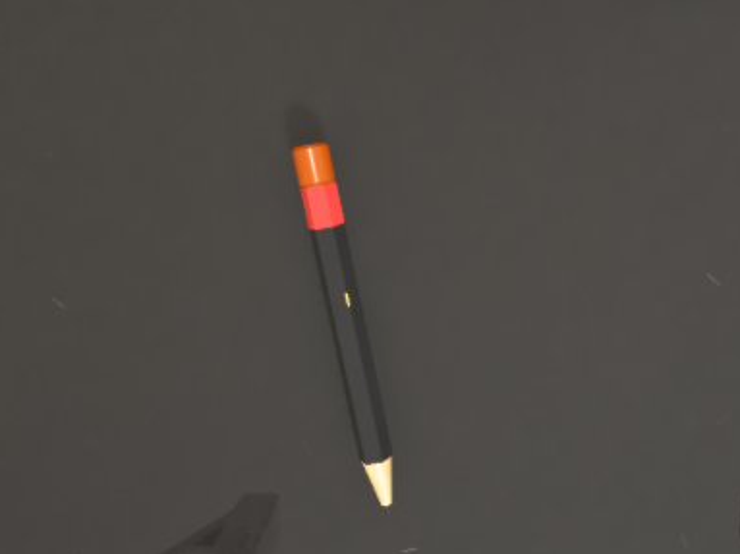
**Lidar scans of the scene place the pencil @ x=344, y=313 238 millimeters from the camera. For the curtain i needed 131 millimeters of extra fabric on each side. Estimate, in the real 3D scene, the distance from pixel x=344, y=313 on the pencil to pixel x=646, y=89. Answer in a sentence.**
The vector from pixel x=344, y=313 on the pencil to pixel x=646, y=89 has a length of 111 millimeters.

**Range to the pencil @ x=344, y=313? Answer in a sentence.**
The pencil @ x=344, y=313 has a depth from the camera of 238 millimeters.

